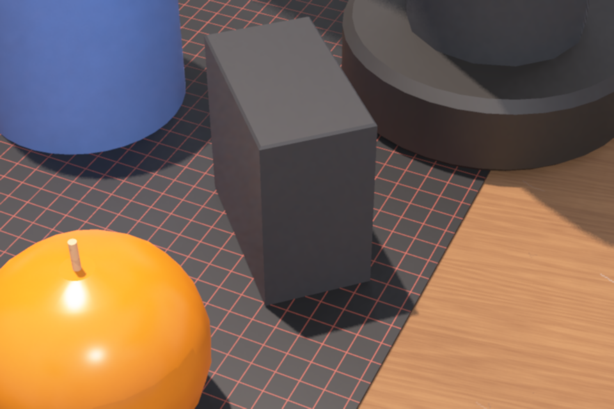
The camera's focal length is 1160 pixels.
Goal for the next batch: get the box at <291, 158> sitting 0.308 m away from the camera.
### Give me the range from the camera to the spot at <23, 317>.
0.317 m

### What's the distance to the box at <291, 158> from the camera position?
0.365 m

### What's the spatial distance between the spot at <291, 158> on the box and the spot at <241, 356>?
0.072 m

